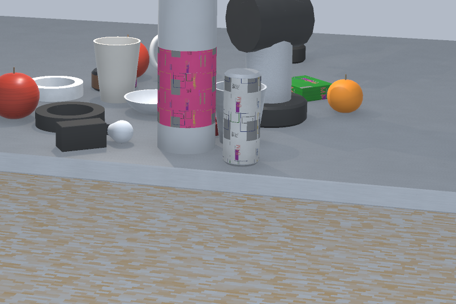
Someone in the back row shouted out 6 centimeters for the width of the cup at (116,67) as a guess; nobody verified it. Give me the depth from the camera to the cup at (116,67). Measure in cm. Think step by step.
Physical size ≈ 6.9 cm
Opposite edges: (97, 70), (136, 70)
Apparent size = 136 - 97 = 39 px
Focal length ≈ 1050 px
Depth = focal length * physical size / apparent size = 1050 * 6.9 / 39 = 185.8 cm
